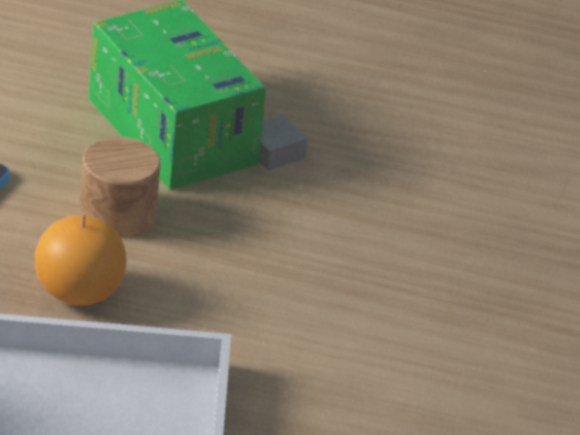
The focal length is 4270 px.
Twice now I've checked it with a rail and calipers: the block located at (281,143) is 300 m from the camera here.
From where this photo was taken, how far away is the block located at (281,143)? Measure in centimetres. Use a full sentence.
It looks closer to 300 cm, so I'd double-check that 300 m.
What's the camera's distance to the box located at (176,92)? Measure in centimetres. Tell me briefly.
295 cm from the camera.
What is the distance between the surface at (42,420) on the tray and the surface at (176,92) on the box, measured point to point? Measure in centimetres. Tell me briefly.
Estimated: 30 cm.
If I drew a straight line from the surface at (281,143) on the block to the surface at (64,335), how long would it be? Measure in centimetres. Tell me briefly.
I get 27 cm.
